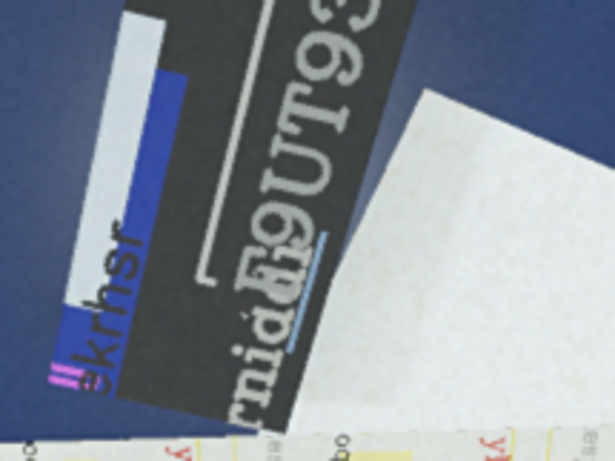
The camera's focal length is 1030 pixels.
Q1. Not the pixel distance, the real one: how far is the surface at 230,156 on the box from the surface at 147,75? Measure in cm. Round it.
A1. 3 centimetres

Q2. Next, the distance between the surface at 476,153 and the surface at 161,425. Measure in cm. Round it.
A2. 12 centimetres

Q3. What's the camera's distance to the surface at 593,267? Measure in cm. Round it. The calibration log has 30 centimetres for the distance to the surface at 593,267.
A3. 30 centimetres

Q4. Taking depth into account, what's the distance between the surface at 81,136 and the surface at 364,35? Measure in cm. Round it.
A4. 8 centimetres

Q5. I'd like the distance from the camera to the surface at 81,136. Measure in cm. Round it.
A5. 28 centimetres

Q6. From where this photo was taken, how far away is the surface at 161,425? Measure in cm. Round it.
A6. 30 centimetres

